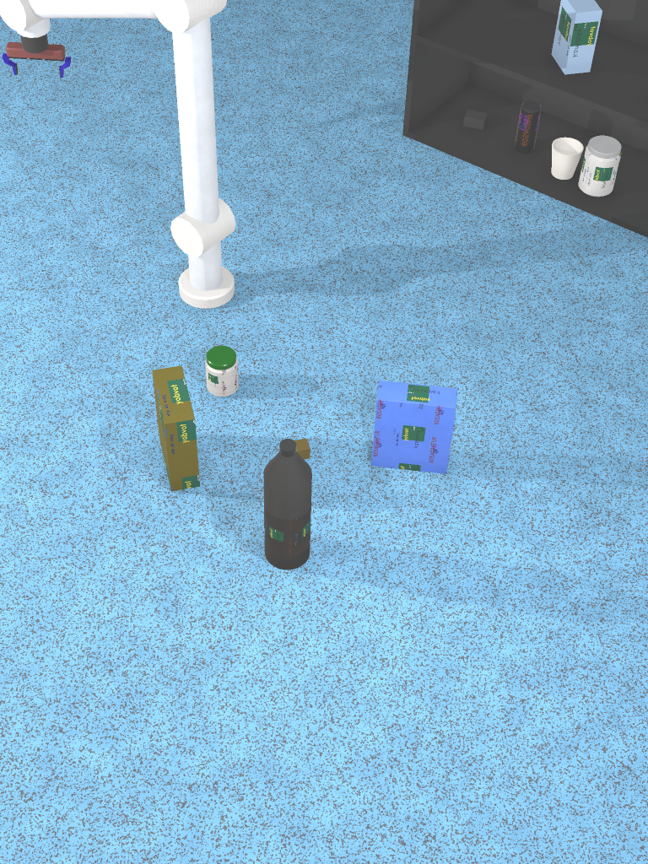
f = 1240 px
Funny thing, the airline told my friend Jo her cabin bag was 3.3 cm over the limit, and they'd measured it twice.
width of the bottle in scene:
8 cm
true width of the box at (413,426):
16 cm
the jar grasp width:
7 cm
